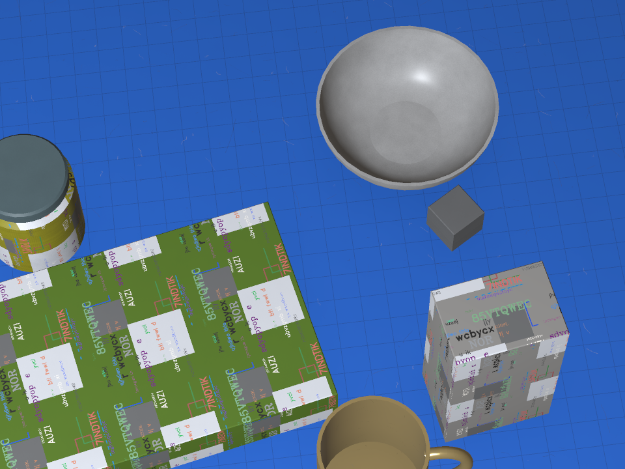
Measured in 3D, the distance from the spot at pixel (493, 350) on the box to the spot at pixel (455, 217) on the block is 0.23 metres.
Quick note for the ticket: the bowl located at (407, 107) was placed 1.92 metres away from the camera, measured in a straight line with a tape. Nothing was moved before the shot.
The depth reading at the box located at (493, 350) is 1.63 metres.
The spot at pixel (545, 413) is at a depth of 1.79 metres.
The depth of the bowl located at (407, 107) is 1.92 metres.
